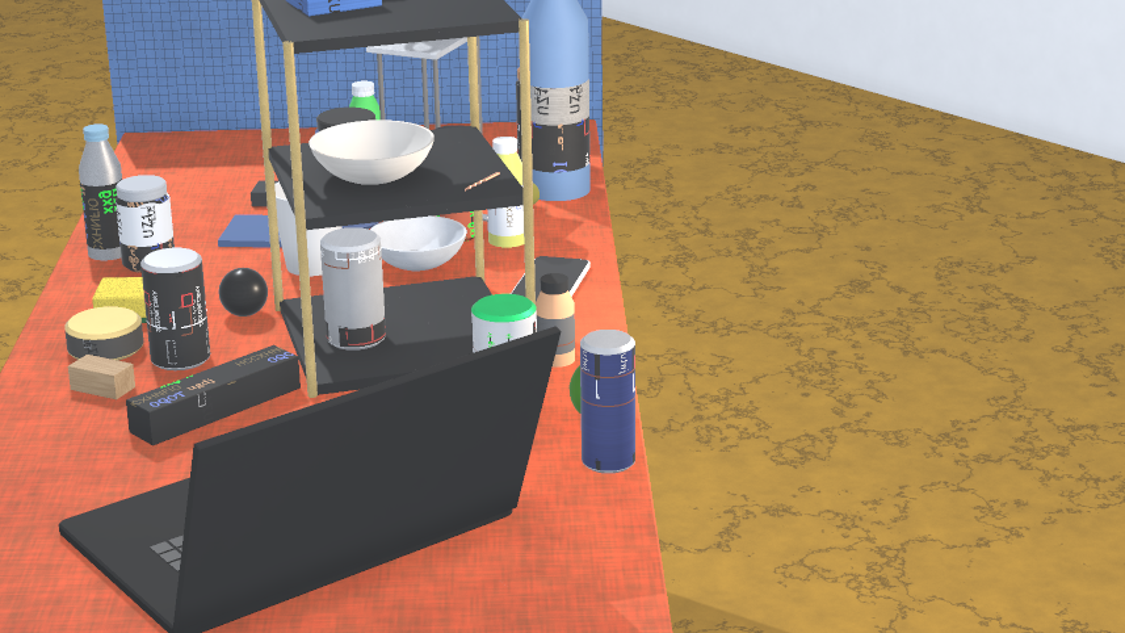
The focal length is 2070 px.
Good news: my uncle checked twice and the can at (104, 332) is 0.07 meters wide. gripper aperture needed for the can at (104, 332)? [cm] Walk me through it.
Physical size = 7.0 cm (as stated)
Answer: 7.0 cm
